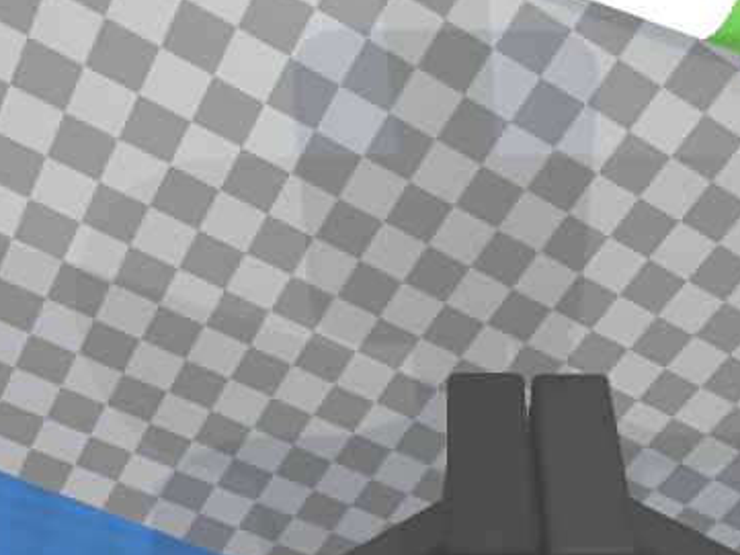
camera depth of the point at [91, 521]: 0.183 m
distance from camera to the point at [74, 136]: 0.139 m
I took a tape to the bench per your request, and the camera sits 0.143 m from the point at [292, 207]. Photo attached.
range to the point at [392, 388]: 0.161 m
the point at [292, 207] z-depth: 0.143 m
